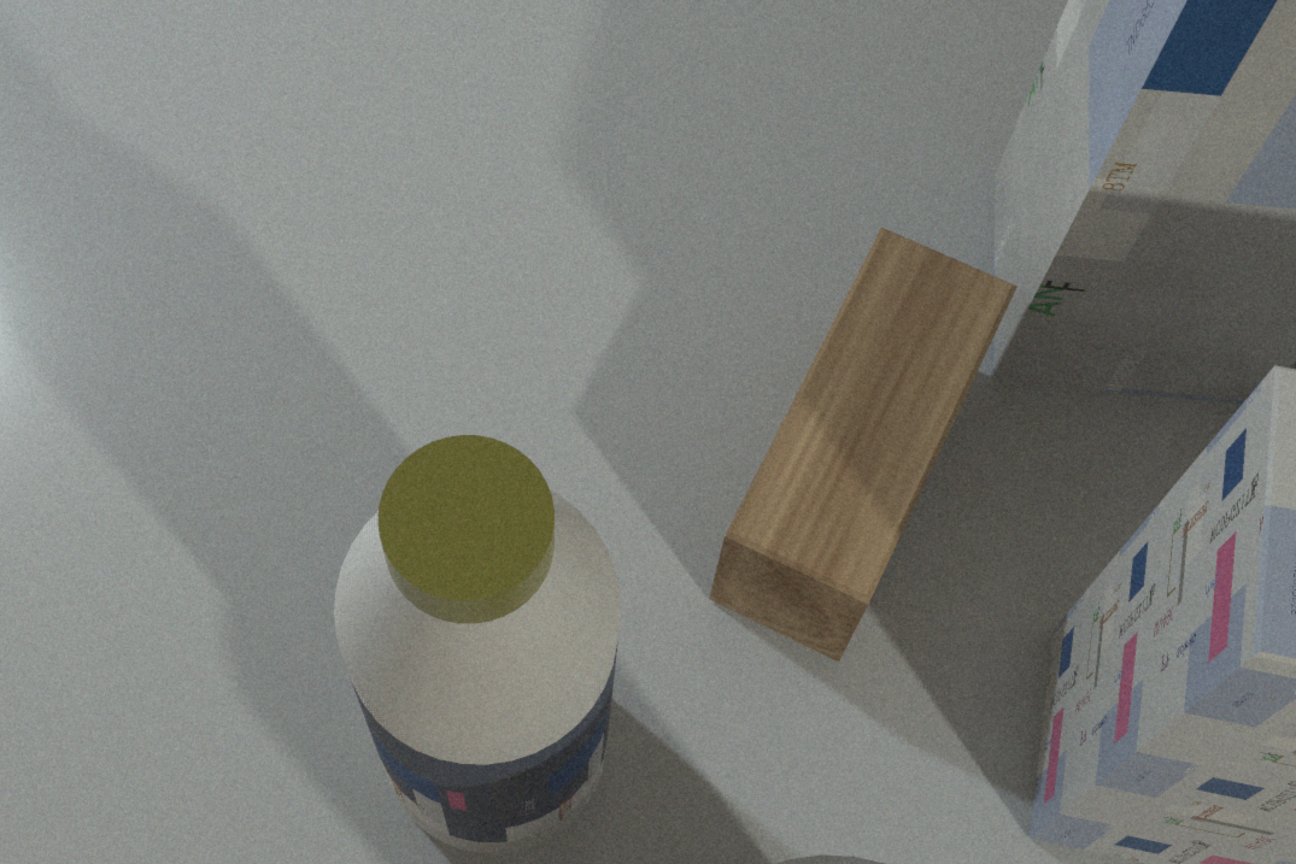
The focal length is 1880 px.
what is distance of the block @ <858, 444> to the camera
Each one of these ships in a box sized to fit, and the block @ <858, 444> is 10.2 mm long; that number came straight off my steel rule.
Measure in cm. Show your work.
10.2 mm can't be right, so I'll go by the picture.
Actual size ≈ 10.2 cm
Edges: (769, 627), (948, 255)
Size in pixels = √((948 − 769)² + (627 − 255)²) = 413 px
Distance from the camera = focal length × actual size / size in pixels = 1880 × 10.2 / 413 = 46.4 cm
